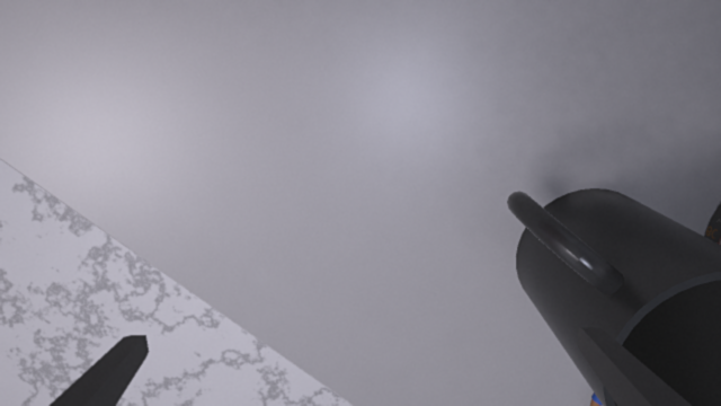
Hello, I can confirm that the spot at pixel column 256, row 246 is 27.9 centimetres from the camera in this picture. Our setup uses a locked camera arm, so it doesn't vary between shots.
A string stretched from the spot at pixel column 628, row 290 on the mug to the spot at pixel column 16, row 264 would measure 141.7 centimetres.
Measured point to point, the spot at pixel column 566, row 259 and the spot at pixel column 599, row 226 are 5.2 centimetres apart.
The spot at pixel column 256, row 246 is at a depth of 27.9 centimetres.
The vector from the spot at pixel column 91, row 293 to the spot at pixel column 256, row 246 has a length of 115.7 centimetres.
